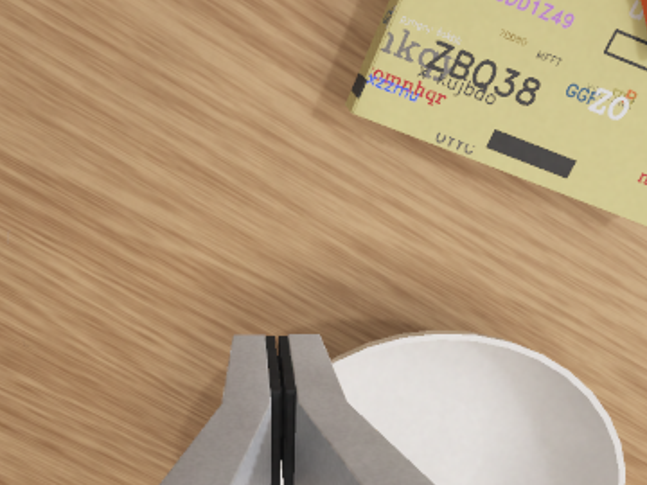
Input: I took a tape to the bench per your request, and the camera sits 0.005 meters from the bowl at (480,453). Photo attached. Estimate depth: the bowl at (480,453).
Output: That 0.005 meters doesn't fit this picture. I'd estimate 0.424 meters.
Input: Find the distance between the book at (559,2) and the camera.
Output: approximately 0.327 meters
